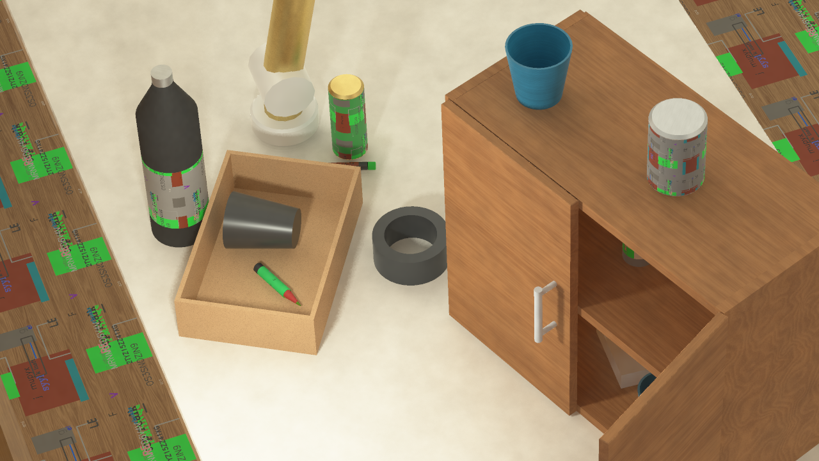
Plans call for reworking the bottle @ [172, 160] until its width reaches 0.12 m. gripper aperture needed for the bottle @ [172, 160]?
0.09 m
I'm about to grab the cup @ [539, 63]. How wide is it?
0.08 m
